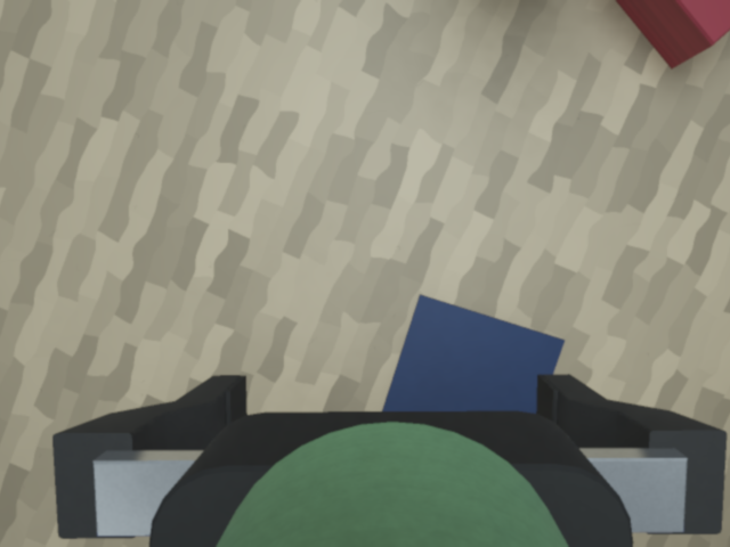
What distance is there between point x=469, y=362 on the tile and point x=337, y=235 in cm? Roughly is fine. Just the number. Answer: 10
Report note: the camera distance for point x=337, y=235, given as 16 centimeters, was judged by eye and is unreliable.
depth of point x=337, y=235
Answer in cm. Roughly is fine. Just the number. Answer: 28
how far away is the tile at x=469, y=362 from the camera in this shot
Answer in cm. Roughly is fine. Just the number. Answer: 28
